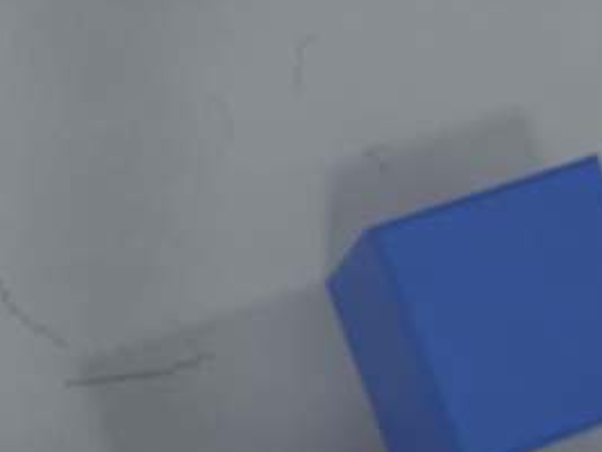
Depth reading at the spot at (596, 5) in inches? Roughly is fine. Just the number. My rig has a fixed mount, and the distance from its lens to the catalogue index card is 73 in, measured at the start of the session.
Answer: 7
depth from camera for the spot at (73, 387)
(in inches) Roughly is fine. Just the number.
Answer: 6
